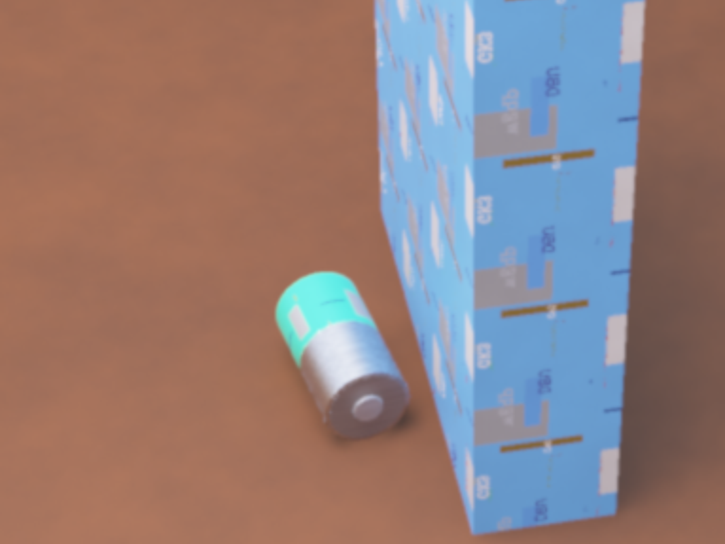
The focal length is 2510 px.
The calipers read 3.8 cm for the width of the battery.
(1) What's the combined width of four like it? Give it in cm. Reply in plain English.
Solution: That would be 15.2 cm.
